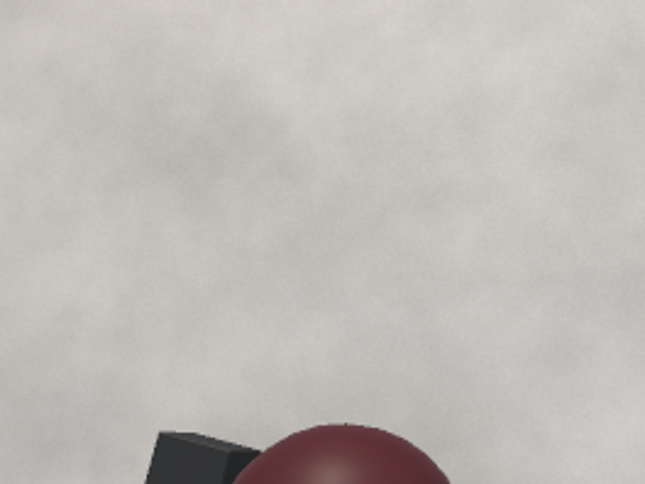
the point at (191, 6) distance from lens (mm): 300
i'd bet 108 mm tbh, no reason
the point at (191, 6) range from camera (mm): 300
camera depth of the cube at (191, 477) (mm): 233
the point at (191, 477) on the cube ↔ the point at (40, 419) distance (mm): 72
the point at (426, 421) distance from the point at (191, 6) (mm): 163
